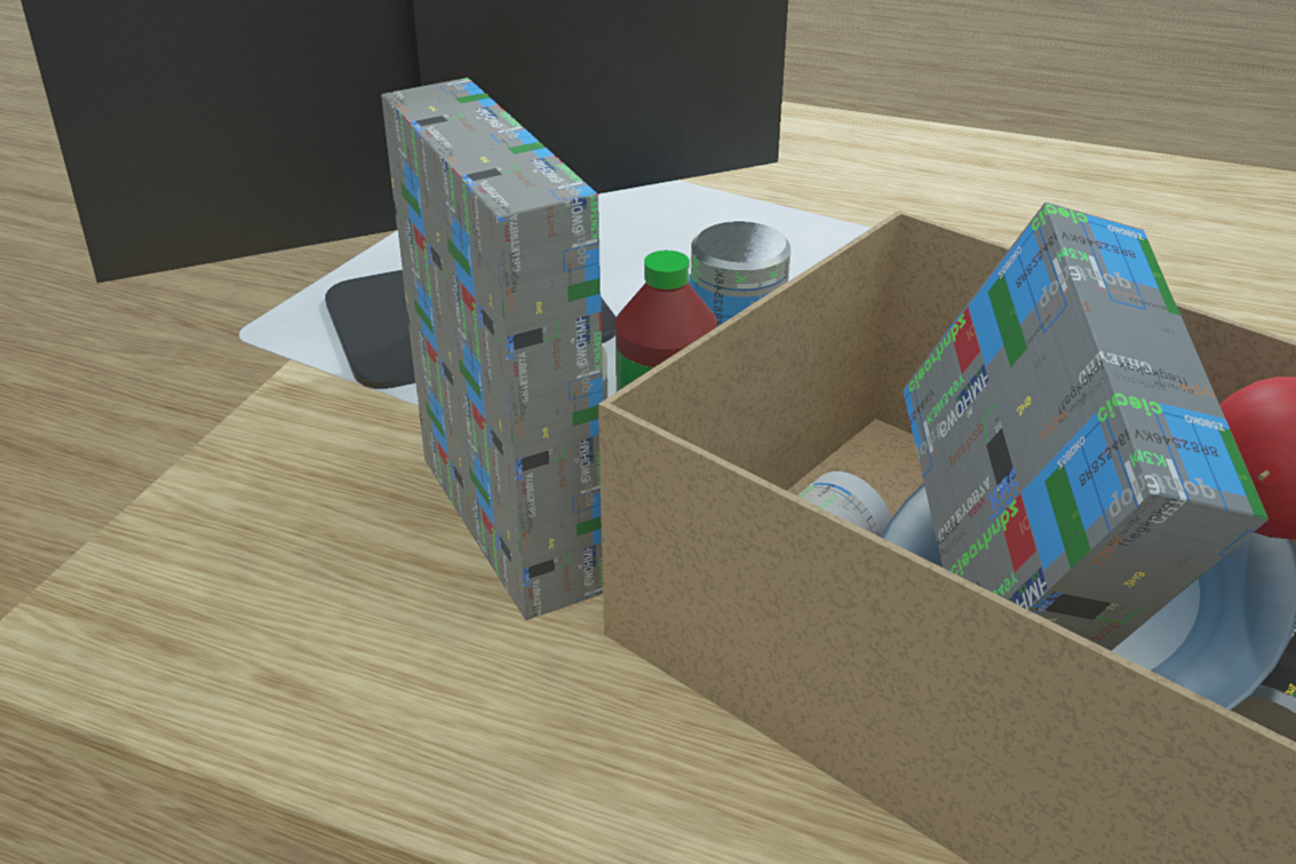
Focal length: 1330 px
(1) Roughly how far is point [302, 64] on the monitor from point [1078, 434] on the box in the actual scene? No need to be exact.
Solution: About 60 cm.
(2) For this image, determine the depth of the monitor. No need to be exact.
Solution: About 95 cm.
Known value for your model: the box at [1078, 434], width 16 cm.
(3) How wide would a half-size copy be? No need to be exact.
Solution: 8 cm.
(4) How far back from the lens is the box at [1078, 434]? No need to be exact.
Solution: About 61 cm.
